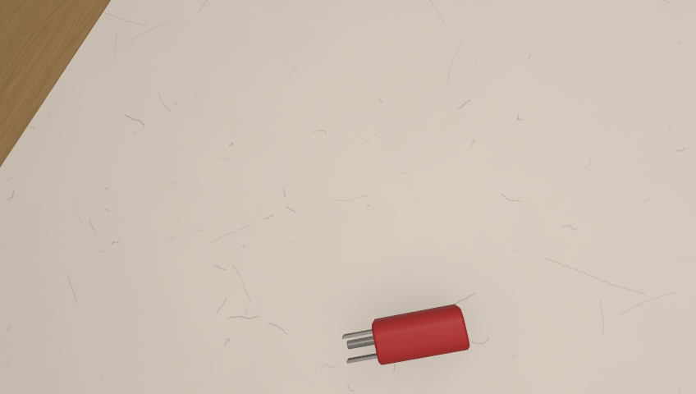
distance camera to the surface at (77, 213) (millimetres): 285
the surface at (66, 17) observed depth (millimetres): 1430
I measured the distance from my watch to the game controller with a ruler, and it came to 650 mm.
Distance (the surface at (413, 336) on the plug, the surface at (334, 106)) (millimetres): 146
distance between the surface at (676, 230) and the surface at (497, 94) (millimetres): 124
